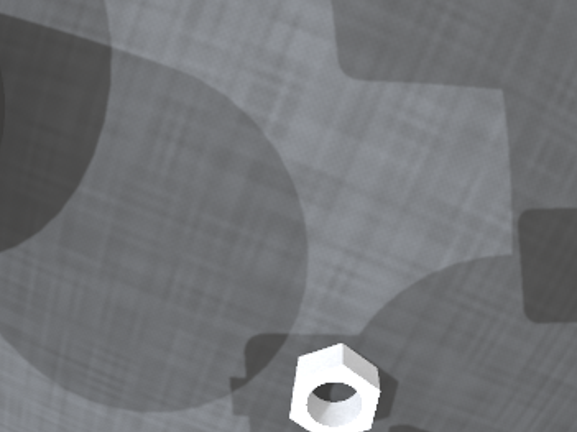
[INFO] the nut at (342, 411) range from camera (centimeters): 12.4
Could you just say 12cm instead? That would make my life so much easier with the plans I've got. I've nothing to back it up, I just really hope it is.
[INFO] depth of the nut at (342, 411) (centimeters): 12.4
